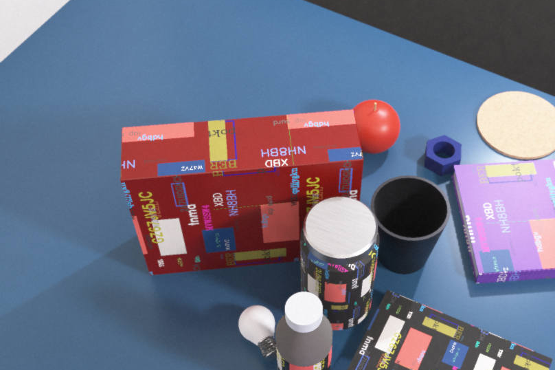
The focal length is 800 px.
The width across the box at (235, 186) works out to 8.3 inches.
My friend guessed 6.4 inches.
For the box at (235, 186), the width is 8.3 inches.
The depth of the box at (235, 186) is 28.1 inches.
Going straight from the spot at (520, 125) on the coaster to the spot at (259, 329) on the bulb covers 15.9 inches.
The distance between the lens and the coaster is 37.1 inches.
